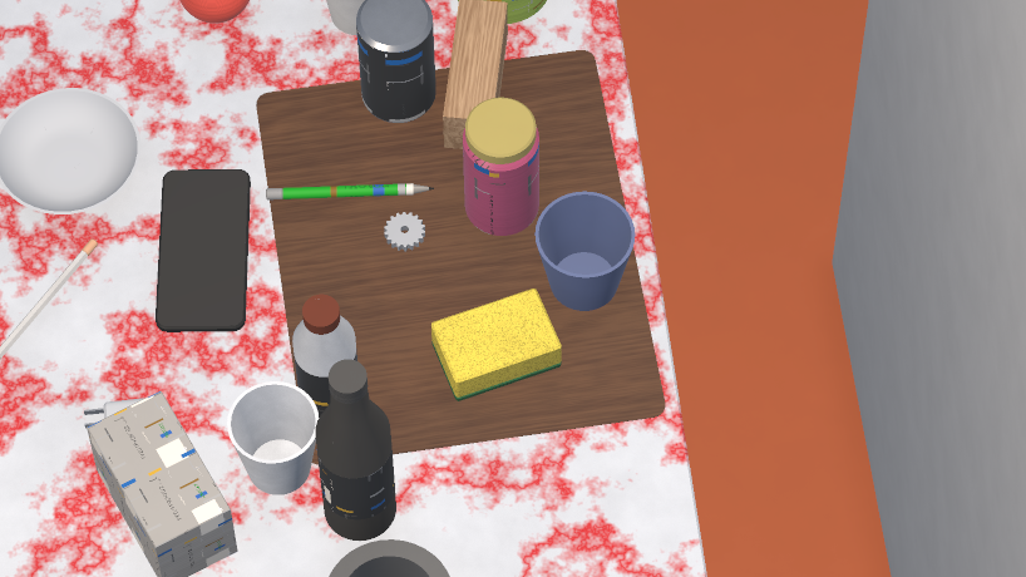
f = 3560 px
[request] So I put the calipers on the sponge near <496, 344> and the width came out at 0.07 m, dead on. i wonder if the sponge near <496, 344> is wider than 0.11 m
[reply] No
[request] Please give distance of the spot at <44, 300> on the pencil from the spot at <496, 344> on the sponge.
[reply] Around 0.39 m
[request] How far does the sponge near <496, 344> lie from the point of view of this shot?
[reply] Around 3 m
